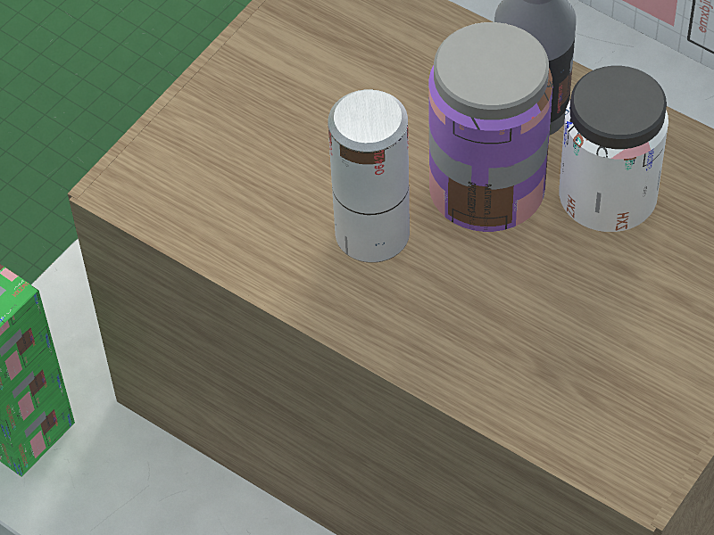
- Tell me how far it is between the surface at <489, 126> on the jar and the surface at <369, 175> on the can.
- roughly 0.09 metres
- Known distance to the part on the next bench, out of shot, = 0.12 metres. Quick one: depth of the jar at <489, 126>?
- roughly 1.38 metres
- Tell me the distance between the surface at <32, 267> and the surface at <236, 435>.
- roughly 1.23 metres
